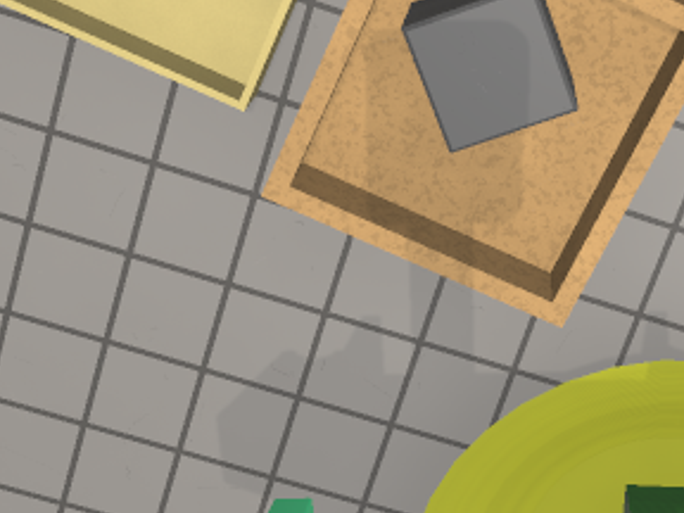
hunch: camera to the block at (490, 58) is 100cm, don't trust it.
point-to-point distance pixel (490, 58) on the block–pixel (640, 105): 7cm
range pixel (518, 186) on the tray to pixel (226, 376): 12cm
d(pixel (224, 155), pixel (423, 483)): 14cm
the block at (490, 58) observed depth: 35cm
